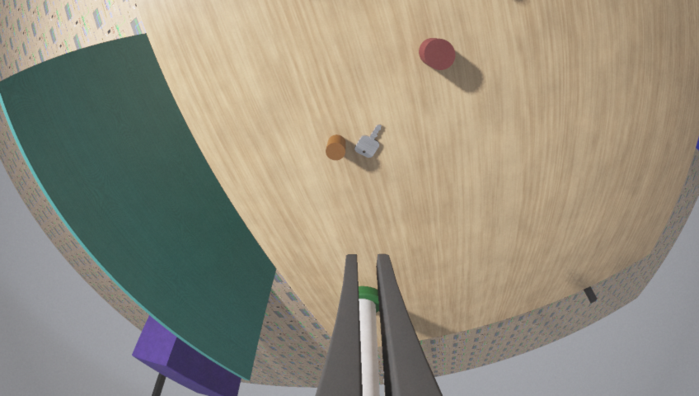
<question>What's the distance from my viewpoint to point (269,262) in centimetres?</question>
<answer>The camera is separated from point (269,262) by 104.2 centimeters.</answer>
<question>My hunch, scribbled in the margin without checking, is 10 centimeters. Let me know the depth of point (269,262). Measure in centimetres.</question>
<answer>The camera is separated from point (269,262) by 104.2 centimeters.</answer>
